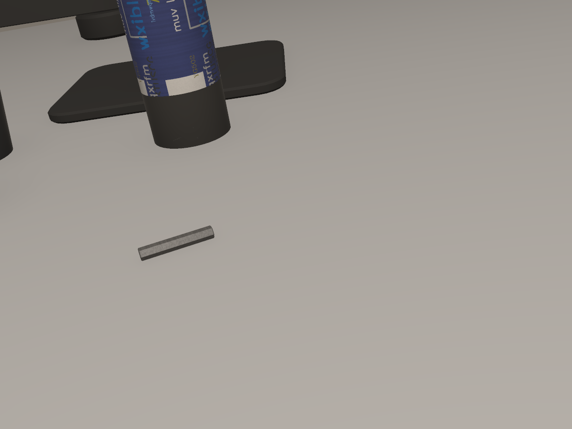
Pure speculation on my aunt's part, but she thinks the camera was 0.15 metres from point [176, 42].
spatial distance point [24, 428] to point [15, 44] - 0.882 metres
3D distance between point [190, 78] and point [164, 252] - 0.159 metres
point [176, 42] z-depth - 0.413 metres
